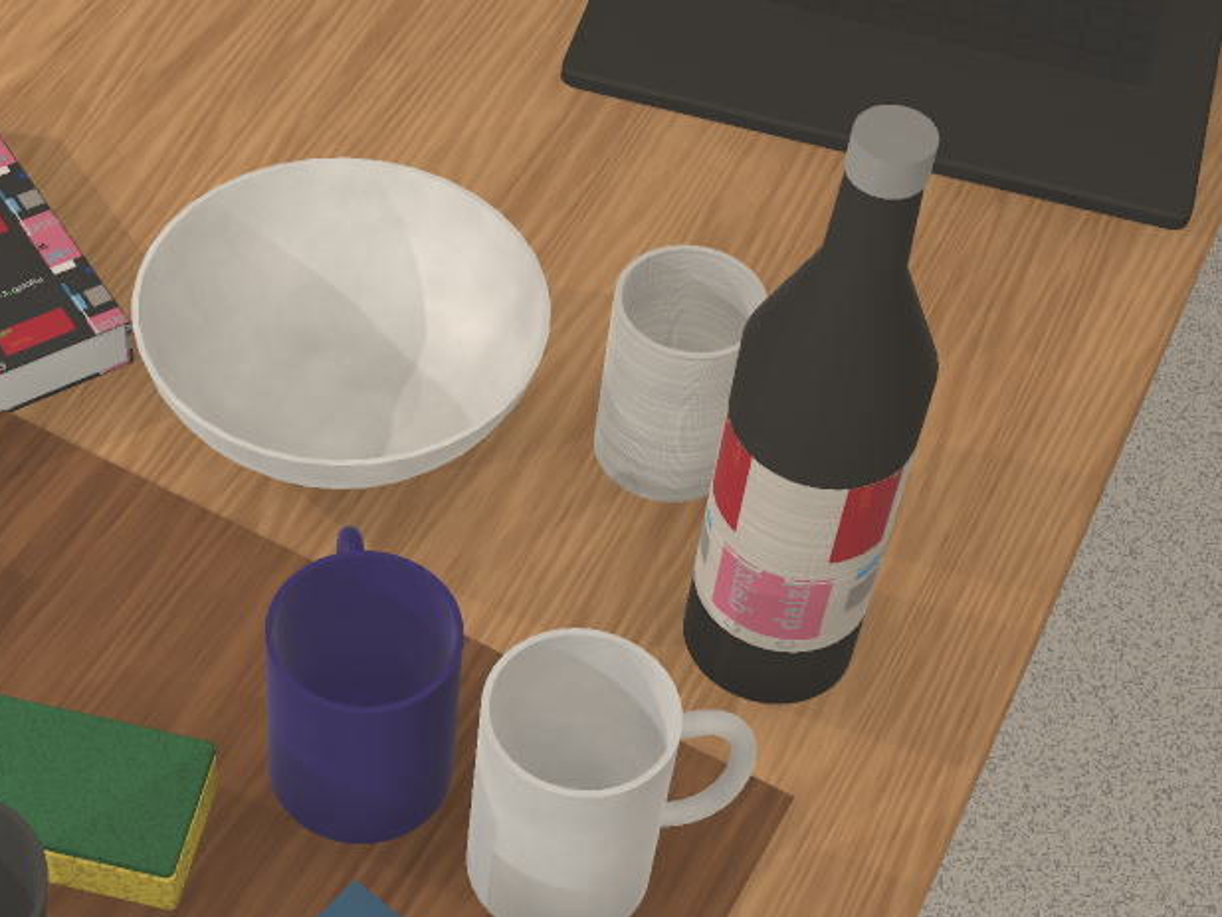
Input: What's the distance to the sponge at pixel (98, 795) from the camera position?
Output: 38.1 in
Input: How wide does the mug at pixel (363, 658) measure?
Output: 3 in
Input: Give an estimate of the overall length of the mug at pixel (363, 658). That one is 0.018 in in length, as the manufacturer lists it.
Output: I think there's been a mix-up: it looks like 5 in, not 0.018 in.
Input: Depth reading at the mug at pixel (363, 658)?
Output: 40.2 in
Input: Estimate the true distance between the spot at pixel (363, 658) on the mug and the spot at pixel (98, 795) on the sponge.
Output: 5.1 in
